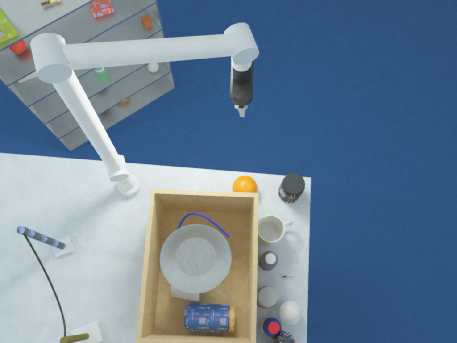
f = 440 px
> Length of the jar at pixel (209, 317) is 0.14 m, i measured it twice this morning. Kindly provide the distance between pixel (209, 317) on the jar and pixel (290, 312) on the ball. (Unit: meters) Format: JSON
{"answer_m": 0.23}
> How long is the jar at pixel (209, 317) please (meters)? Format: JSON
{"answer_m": 0.14}
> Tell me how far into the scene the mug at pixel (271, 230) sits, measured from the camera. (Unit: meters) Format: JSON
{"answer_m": 1.39}
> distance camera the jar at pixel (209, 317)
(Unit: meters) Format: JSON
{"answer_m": 1.23}
